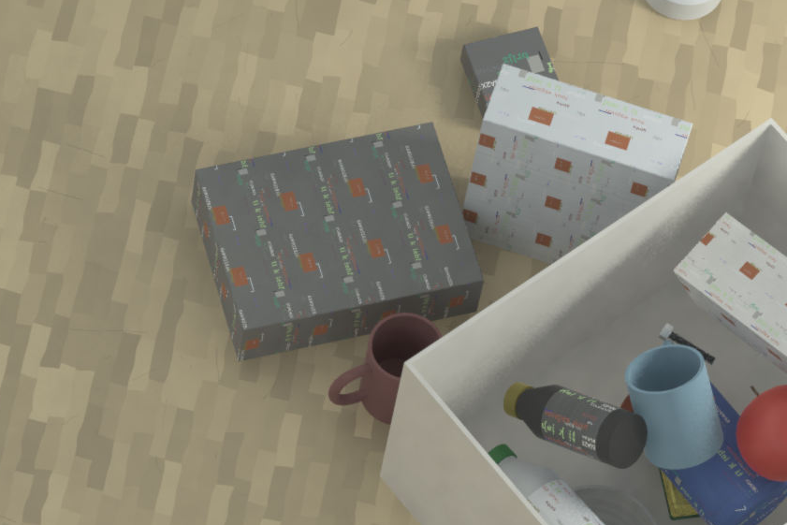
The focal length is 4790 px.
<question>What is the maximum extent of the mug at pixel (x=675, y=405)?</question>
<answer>Approximately 0.1 meters.</answer>
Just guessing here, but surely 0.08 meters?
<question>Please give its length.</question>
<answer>Approximately 0.1 meters.</answer>
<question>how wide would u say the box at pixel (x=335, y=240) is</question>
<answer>Approximately 0.22 meters.</answer>
